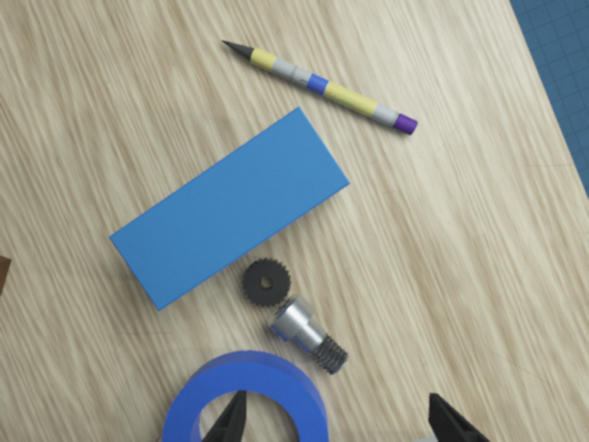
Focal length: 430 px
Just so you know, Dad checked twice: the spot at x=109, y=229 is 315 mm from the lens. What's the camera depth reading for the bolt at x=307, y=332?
It's 287 mm away.
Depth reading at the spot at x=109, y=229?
315 mm from the camera.
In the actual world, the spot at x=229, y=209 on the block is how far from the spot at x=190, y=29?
It comes to 154 mm.
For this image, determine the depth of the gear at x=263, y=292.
Depth: 300 mm.
